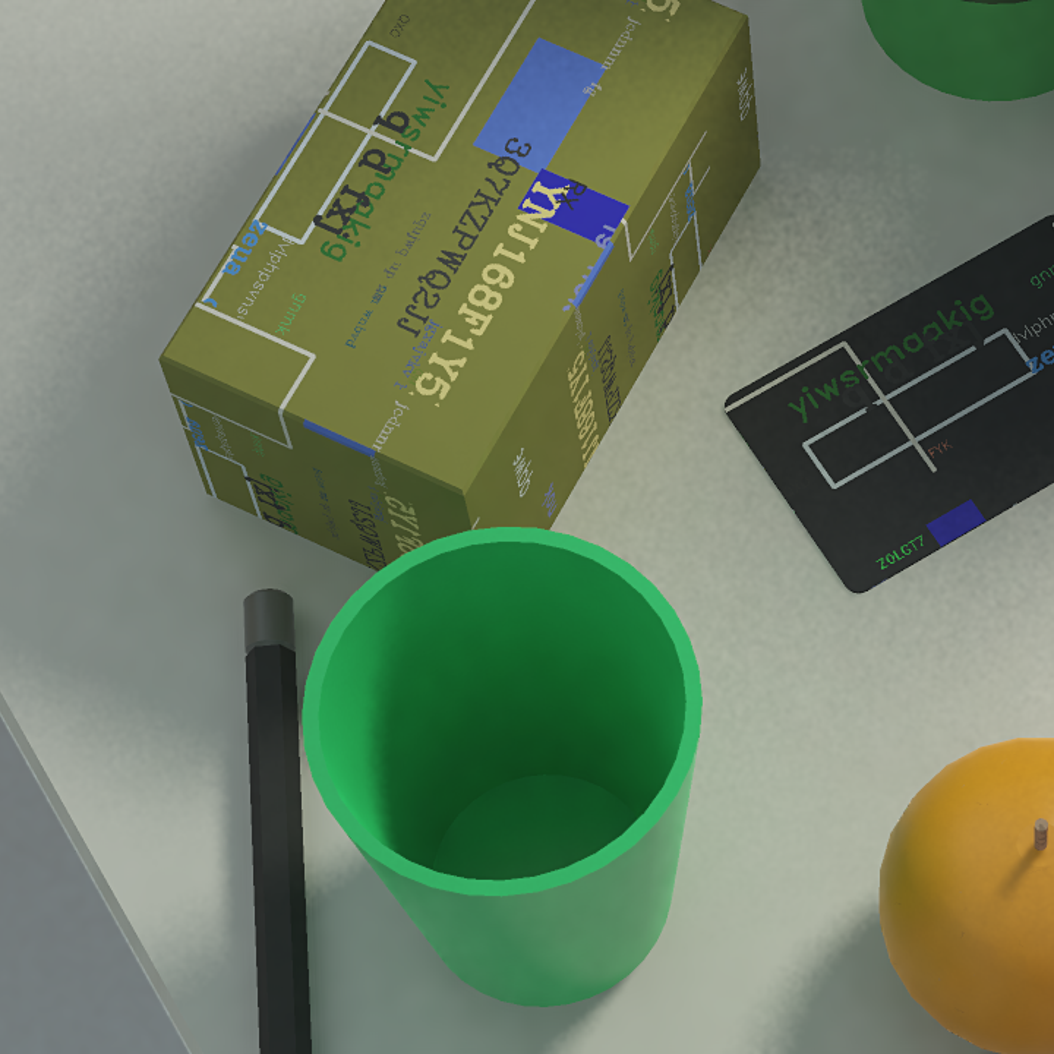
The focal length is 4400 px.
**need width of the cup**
7.1 centimetres

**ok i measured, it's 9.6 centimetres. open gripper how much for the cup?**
9.6 centimetres

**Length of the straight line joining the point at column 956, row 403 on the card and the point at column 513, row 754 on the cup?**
16.7 centimetres

